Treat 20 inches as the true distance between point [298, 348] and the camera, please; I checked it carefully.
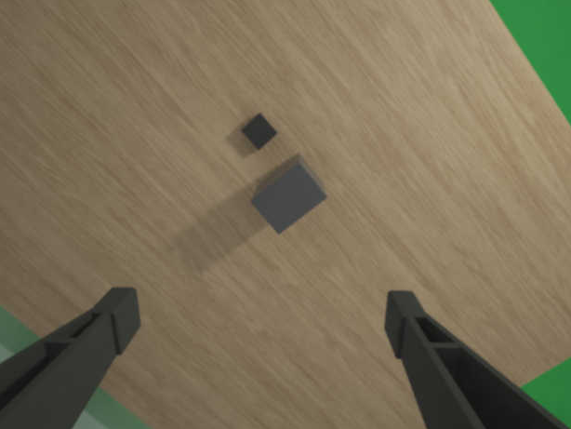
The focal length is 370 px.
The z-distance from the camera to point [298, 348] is 20 inches.
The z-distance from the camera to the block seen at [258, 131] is 16.1 inches.
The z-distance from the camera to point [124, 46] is 15.8 inches.
